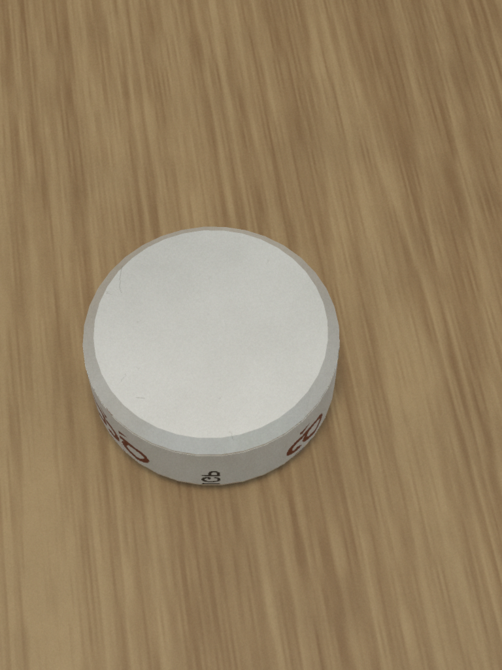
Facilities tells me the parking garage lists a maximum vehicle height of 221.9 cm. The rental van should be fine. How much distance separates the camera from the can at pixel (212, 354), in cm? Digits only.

41

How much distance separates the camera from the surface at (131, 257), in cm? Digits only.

42.7

